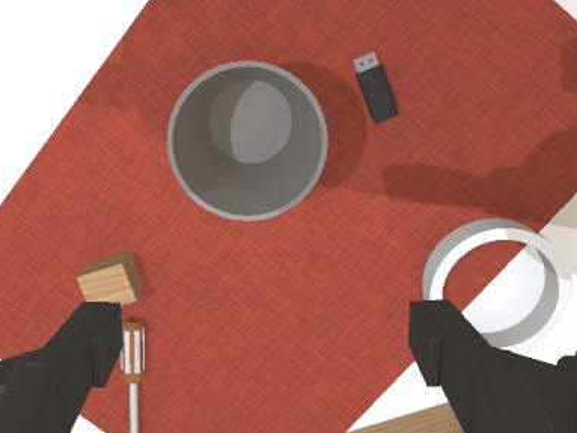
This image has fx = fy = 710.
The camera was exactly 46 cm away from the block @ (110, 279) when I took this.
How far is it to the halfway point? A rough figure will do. 23 cm
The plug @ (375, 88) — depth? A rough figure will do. 45 cm
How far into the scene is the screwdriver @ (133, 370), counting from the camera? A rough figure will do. 49 cm
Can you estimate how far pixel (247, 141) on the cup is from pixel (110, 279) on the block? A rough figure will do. 13 cm
